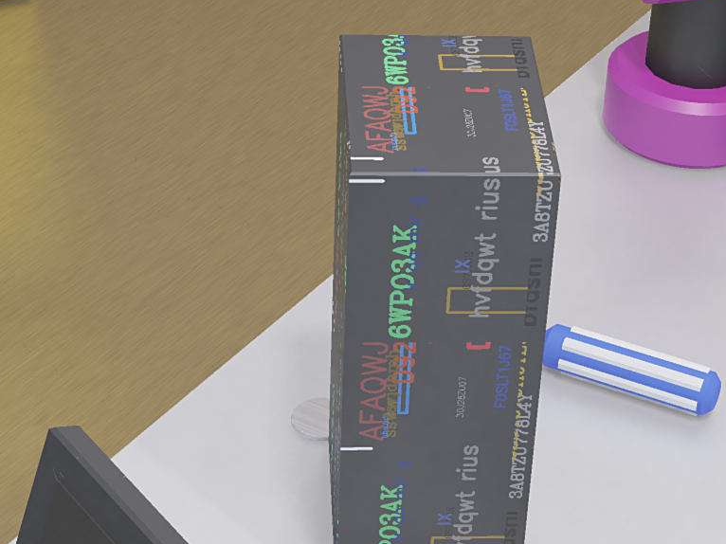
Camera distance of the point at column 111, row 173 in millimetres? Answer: around 2505 millimeters
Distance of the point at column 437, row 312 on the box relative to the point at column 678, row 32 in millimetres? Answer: around 339 millimeters
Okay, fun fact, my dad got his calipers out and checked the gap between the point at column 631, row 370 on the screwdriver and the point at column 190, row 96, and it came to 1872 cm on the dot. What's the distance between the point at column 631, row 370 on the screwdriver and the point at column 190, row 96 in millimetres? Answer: That 1872 cm doesn't fit this picture. I'd estimate 1872 millimeters.
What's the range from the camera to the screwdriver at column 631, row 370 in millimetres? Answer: around 833 millimeters
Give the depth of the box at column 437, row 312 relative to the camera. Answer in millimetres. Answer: around 673 millimeters
